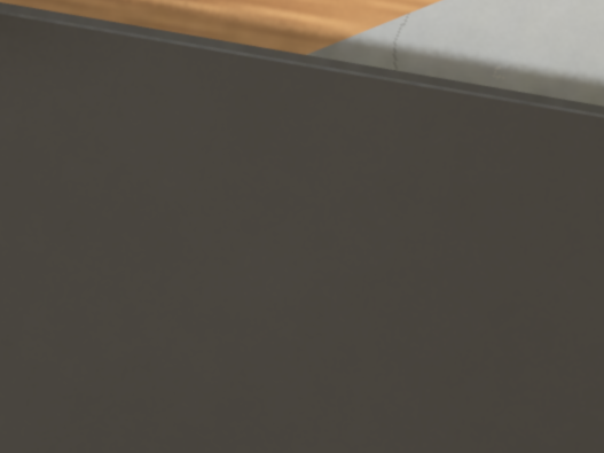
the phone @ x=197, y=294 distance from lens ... 35.4 cm
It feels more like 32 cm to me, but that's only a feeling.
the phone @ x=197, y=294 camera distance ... 35.4 cm
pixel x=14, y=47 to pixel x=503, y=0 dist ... 7.2 cm
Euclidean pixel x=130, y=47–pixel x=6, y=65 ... 1.8 cm
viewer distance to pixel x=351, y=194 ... 35.8 cm
